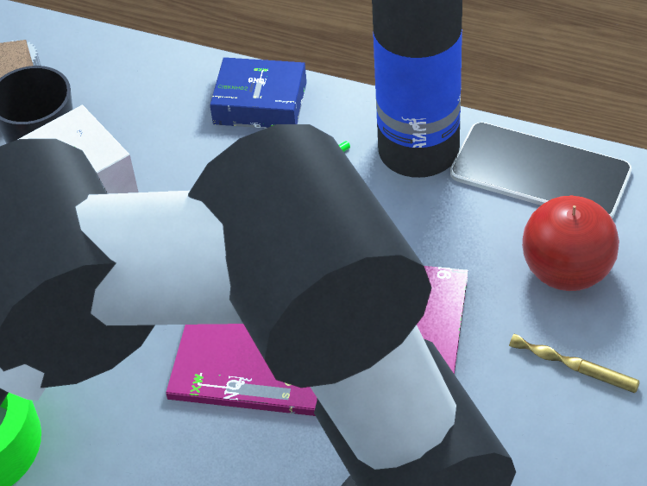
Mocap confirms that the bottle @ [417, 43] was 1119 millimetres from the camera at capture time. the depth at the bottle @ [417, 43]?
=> The camera is 1119 millimetres from the bottle @ [417, 43].
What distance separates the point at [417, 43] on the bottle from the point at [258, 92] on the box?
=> 203 millimetres
